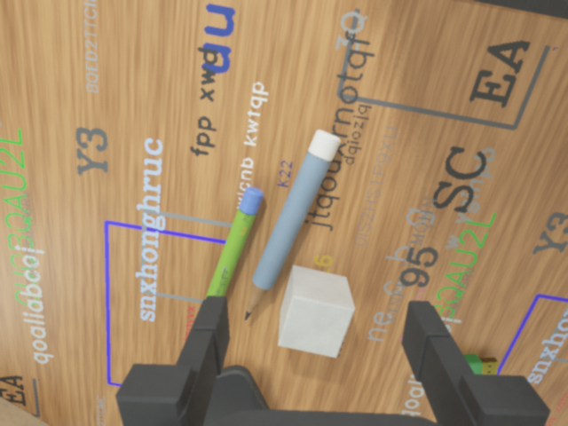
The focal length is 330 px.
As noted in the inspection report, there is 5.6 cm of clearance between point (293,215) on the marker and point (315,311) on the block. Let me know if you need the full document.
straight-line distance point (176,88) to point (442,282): 20.3 cm
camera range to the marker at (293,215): 19 cm
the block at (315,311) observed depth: 18.7 cm
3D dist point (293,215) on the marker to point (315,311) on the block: 5.6 cm
